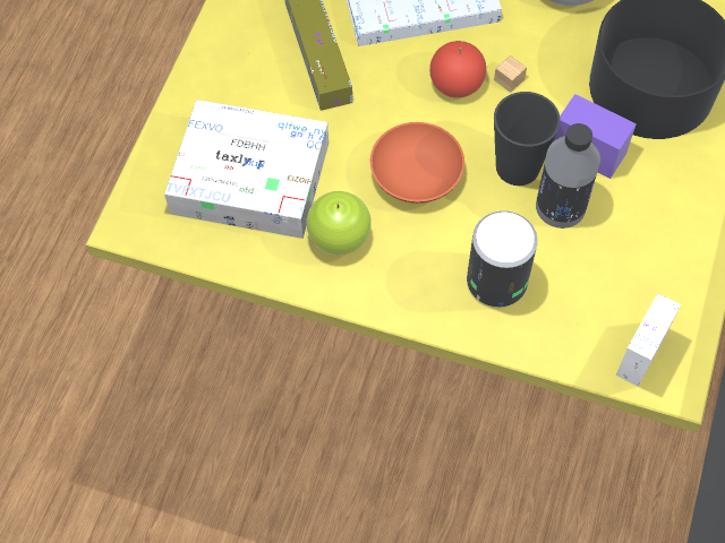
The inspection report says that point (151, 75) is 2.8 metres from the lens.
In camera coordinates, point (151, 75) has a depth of 2.8 metres.
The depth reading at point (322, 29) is 1.65 metres.
